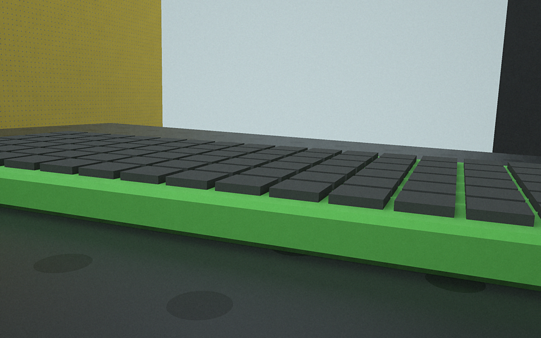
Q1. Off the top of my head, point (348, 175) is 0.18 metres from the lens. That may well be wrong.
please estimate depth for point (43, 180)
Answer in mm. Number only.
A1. 169

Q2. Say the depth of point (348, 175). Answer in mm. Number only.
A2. 178

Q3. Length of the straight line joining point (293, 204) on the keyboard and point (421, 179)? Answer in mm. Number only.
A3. 55

